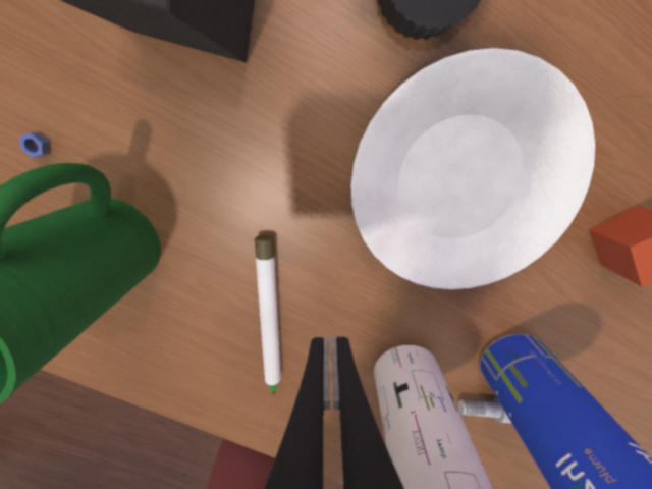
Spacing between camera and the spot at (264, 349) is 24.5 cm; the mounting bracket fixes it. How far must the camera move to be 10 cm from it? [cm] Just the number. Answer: 14.5
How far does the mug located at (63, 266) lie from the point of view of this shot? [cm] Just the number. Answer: 14.8
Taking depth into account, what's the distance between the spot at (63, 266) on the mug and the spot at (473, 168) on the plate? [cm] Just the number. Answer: 23.2
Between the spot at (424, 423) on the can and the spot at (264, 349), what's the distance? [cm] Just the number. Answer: 12.5
